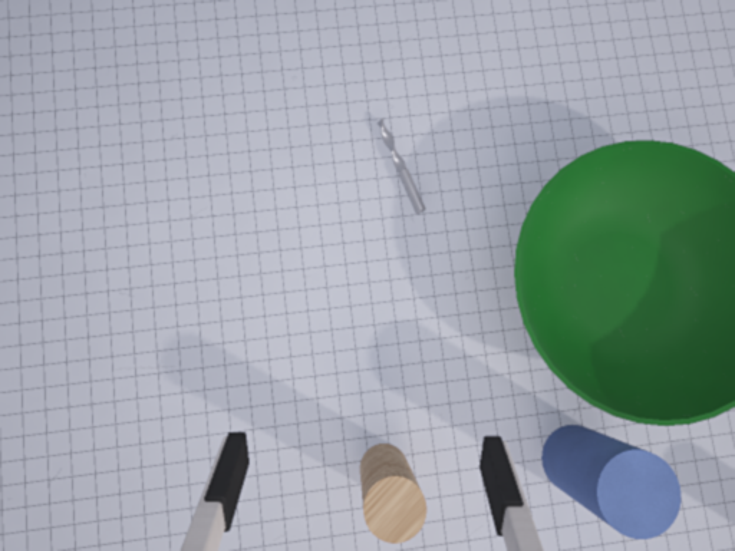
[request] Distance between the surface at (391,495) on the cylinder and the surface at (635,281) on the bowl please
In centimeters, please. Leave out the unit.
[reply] 19.7
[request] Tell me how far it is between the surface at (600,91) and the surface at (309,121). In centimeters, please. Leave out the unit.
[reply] 19
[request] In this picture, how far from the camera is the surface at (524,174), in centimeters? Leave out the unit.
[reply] 30.4
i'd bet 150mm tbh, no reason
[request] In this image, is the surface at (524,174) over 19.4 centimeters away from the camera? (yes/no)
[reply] yes
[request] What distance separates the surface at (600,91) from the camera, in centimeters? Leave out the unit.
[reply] 31.3
